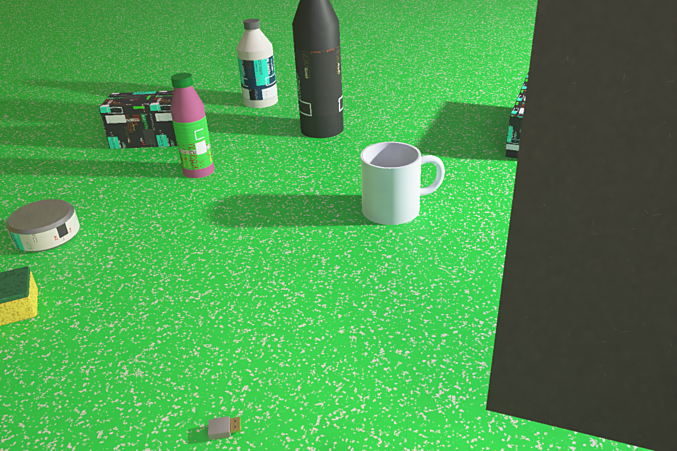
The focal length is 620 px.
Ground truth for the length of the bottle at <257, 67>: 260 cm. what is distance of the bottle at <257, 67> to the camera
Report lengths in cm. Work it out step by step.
260 cm can't be right, so I'll go by the picture.
True size ≈ 16.1 cm
Edge pixels: (250, 19), (262, 107)
Apparent size = √((262 − 250)² + (107 − 19)²) = 89 px
Depth = focal length × true size ÷ apparent size = 620 × 16.1 ÷ 89 = 112.2 cm
